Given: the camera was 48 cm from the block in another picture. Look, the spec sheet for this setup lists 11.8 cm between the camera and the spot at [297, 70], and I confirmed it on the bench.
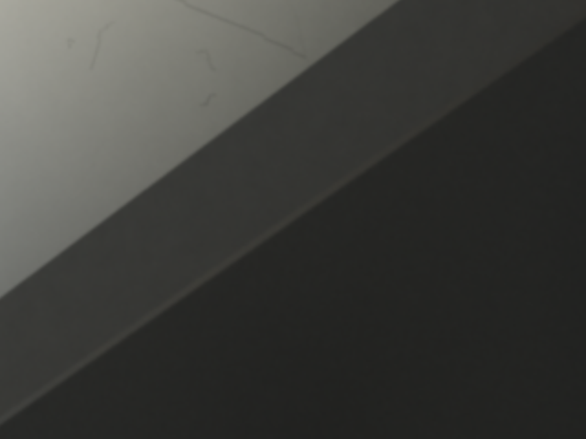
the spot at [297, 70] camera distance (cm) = 11.8
